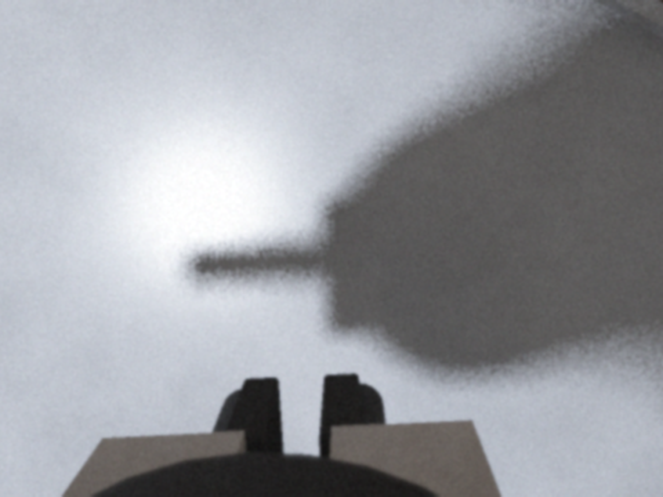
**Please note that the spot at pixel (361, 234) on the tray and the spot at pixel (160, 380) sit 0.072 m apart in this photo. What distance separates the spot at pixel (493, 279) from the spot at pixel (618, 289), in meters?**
I get 0.036 m.

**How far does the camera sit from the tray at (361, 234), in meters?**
0.225 m from the camera.

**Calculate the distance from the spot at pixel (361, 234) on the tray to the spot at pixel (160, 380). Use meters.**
No need to estimate: it's 0.072 m.

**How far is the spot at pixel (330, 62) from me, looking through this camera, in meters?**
The camera is 0.216 m from the spot at pixel (330, 62).

